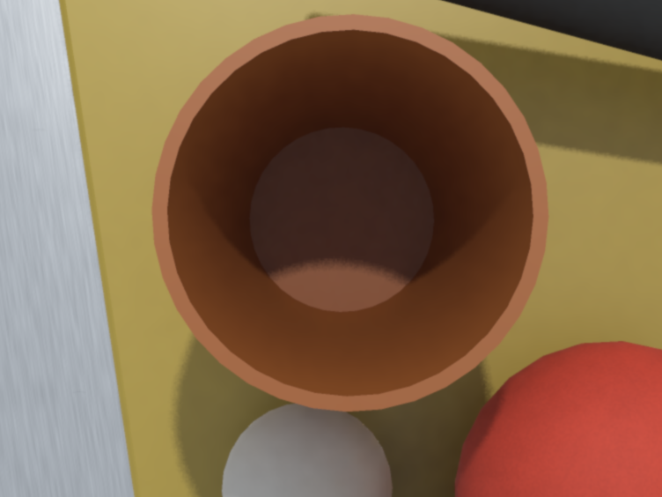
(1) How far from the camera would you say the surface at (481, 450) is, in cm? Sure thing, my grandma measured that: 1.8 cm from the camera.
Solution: It looks closer to 38.7 cm, so I'd double-check that 1.8 cm.
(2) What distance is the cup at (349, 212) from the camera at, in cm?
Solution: 43 cm.
